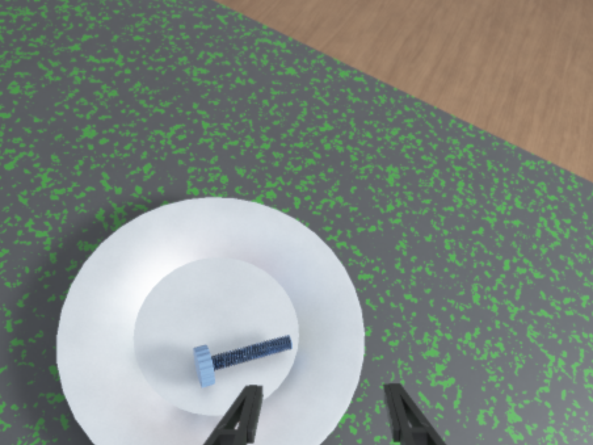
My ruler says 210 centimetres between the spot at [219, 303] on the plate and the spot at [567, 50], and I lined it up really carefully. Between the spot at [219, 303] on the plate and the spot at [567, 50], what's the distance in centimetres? 210 centimeters
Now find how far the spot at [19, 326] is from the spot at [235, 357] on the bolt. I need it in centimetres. 12.5 centimeters
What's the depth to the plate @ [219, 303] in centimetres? 34.9 centimeters
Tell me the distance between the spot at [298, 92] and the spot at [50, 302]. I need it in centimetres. 25 centimeters
